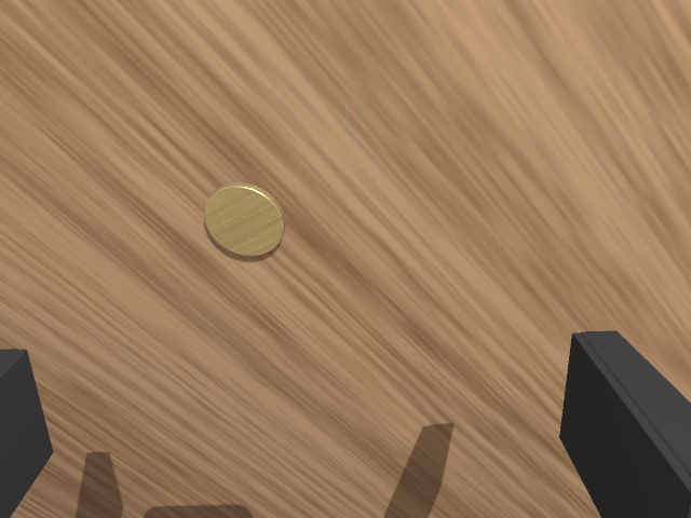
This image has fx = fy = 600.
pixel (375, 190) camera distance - 131 mm.
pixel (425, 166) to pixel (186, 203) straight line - 56 mm.
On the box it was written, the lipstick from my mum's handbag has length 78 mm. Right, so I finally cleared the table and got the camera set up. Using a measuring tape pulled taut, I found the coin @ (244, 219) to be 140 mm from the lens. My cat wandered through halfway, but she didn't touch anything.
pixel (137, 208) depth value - 145 mm.
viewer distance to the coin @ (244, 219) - 140 mm.
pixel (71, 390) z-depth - 191 mm.
